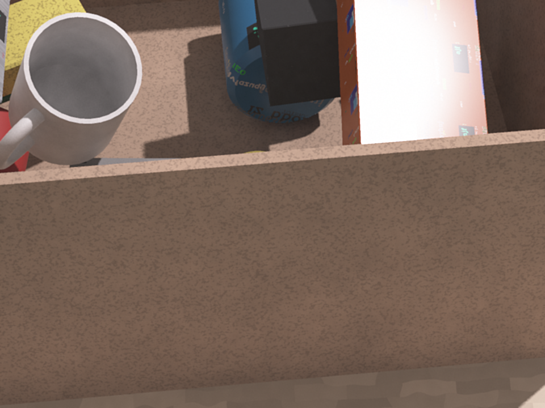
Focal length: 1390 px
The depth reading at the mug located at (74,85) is 0.95 metres.
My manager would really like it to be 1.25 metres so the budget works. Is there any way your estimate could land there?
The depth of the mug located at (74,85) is 0.95 metres.
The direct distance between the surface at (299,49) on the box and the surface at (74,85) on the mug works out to 0.16 metres.
